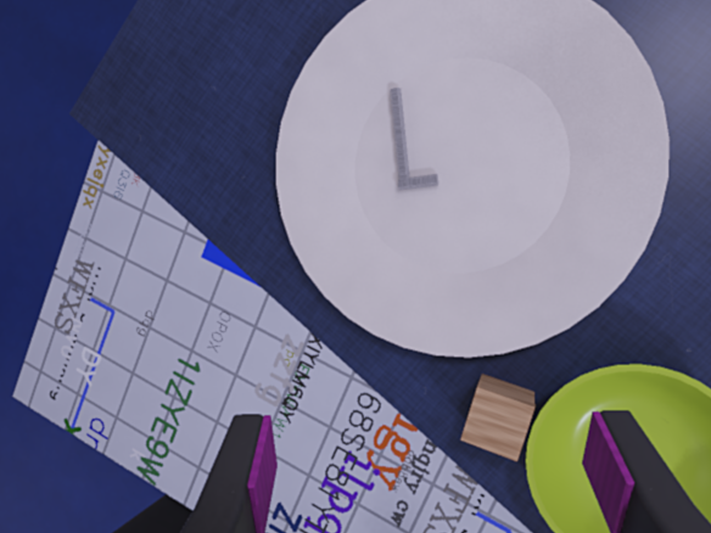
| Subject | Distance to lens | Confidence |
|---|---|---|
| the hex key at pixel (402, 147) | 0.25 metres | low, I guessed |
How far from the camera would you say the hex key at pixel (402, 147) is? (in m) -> The hex key at pixel (402, 147) sits about 0.303 metres away.
